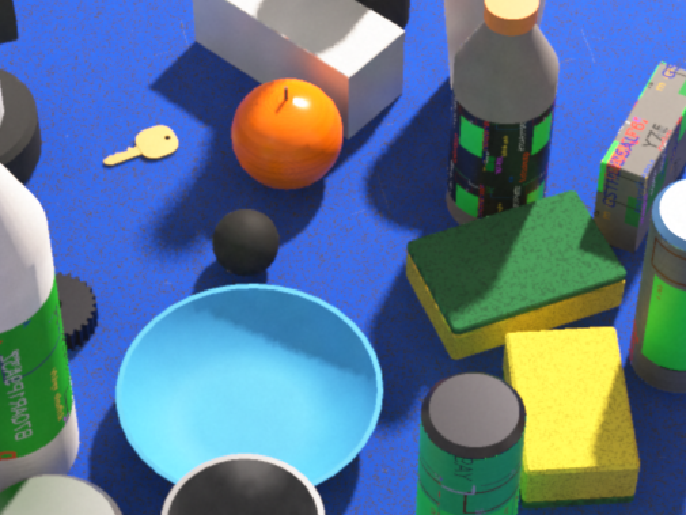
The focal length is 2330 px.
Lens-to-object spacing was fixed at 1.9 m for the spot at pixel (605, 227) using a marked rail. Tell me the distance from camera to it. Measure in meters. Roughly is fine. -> 1.9 m.
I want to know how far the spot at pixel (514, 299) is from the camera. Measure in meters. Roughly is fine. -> That's 1.8 m.
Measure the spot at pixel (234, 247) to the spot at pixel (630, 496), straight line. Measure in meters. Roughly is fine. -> Straight line: 0.4 m.
